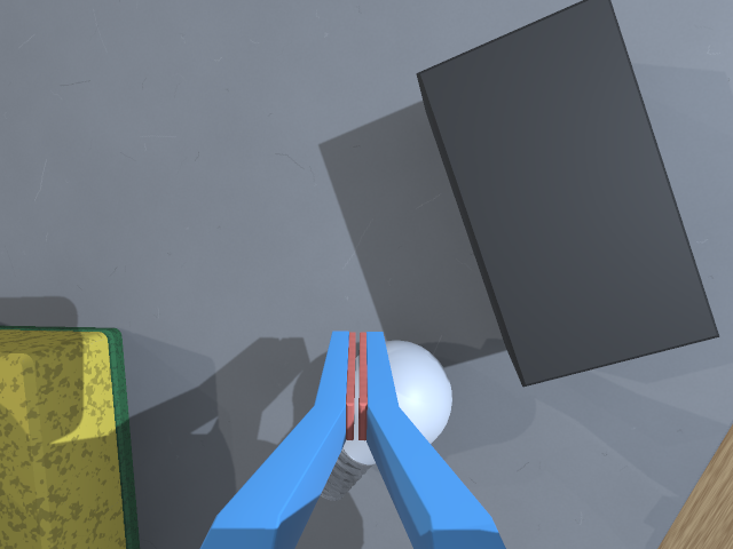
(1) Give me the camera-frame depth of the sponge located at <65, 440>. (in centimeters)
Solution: about 14.1 centimeters
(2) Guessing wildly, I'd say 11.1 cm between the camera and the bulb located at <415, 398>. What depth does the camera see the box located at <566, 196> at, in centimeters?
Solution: about 9.6 centimeters
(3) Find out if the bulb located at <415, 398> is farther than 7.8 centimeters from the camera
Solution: yep
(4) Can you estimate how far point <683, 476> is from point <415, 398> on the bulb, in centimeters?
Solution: about 9 centimeters
